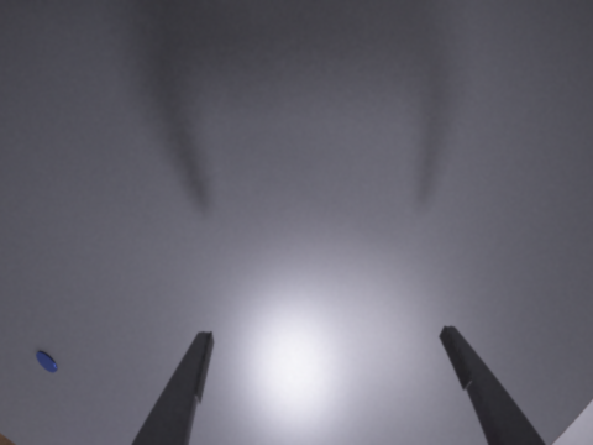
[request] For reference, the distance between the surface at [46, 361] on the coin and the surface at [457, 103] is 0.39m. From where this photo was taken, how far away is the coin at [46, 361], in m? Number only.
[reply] 0.184
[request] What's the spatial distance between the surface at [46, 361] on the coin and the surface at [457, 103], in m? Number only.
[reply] 0.39
